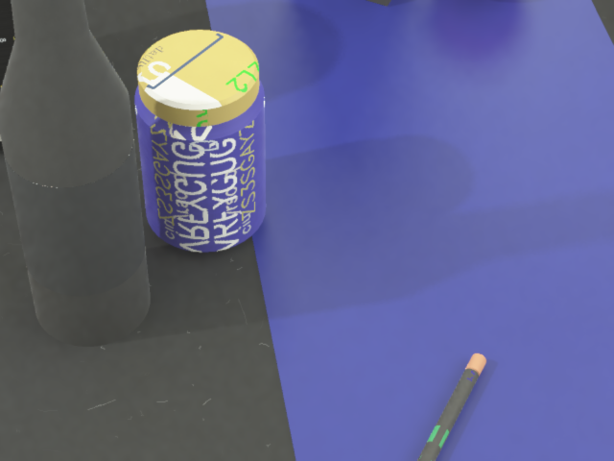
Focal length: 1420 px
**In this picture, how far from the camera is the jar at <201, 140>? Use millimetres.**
Roughly 699 mm.

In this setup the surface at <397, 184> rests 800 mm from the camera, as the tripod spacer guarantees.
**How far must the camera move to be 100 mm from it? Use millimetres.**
700 mm.

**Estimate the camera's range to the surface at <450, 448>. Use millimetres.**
Roughly 679 mm.

